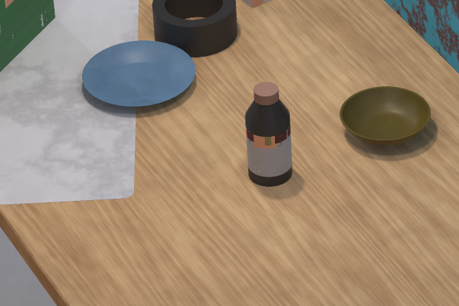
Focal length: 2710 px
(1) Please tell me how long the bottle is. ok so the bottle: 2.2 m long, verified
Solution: It looks closer to 0.13 m, so I'd double-check that 2.2 m.
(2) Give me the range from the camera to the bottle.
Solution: 3.24 m
